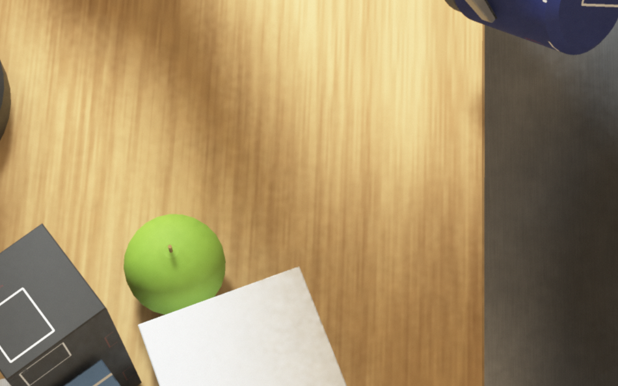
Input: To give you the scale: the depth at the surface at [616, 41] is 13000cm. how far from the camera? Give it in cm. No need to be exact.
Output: 13000cm can't be right. It looks like about 199cm.
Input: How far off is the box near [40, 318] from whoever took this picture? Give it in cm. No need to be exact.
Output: ~80cm
